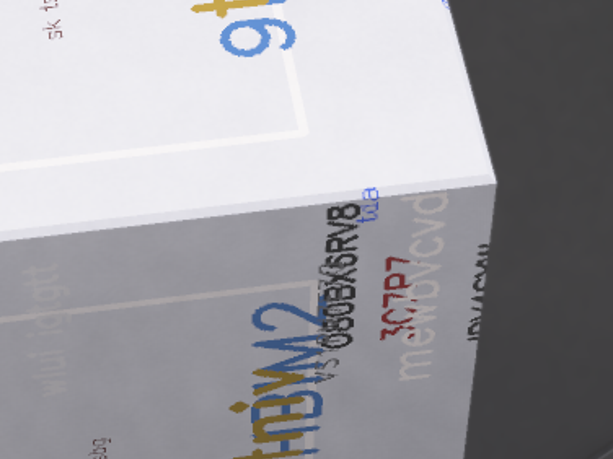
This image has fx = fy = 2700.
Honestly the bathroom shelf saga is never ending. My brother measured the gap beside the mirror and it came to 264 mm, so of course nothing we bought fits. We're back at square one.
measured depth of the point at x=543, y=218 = 483 mm.
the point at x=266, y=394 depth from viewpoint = 325 mm.
